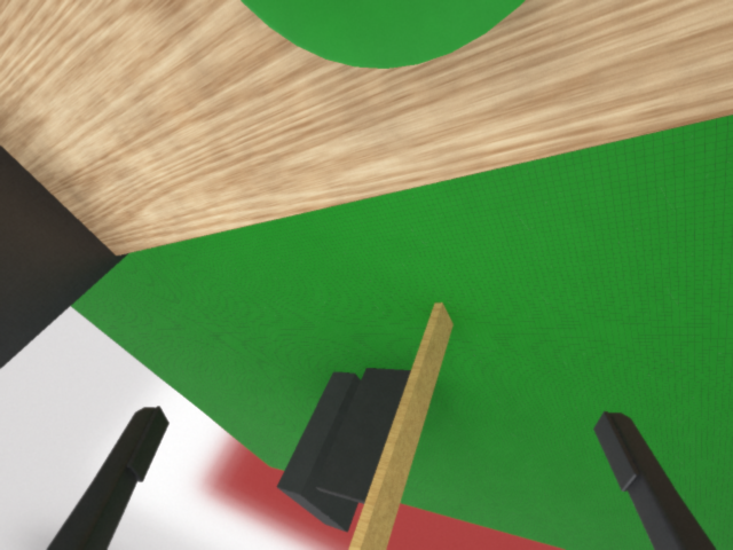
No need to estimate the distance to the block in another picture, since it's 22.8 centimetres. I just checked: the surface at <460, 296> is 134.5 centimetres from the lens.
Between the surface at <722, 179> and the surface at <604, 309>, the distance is 45.7 centimetres.
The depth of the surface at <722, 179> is 81.4 centimetres.
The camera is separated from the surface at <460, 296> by 134.5 centimetres.
